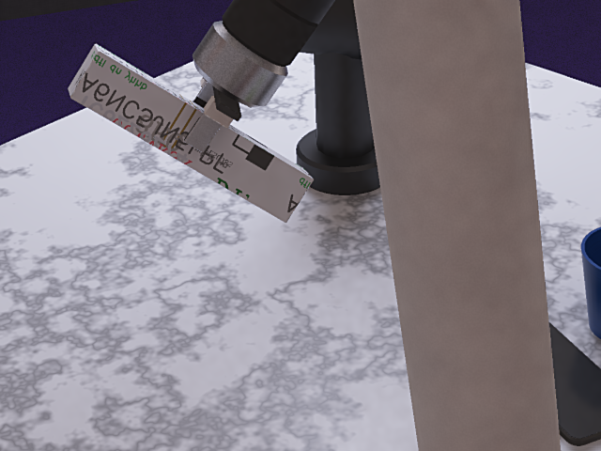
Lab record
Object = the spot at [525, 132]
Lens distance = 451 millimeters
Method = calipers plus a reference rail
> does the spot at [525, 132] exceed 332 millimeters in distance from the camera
Yep.
